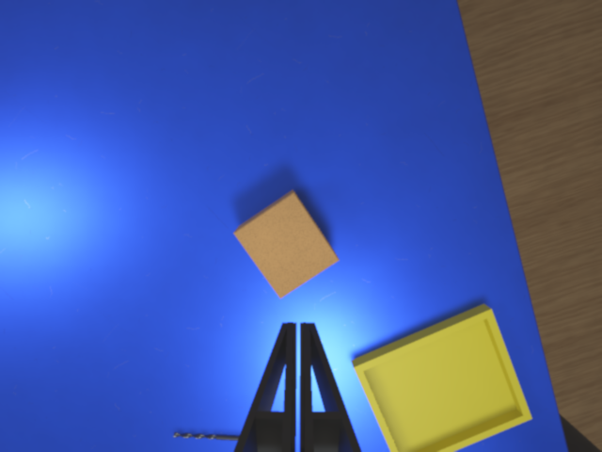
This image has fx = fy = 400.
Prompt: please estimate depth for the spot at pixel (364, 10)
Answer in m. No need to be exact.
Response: approx. 0.31 m

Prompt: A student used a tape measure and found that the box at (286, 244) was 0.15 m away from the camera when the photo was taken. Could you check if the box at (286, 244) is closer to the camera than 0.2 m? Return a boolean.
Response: true

